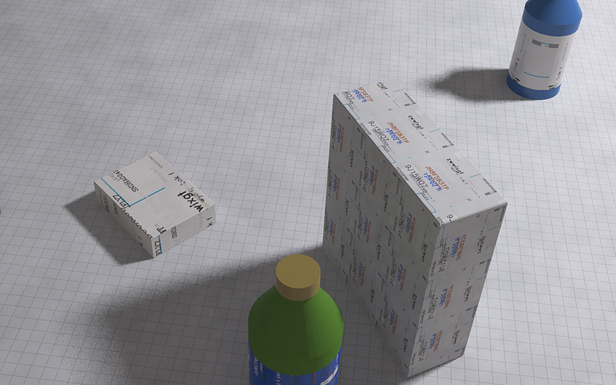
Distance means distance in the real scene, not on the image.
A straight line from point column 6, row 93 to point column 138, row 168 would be 24cm long.
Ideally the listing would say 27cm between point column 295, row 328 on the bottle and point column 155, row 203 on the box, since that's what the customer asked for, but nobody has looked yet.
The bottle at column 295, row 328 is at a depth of 54cm.
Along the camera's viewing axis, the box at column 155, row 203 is 79cm out.
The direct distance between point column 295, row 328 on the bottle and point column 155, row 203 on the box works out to 29cm.
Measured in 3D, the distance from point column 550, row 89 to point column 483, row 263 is 43cm.
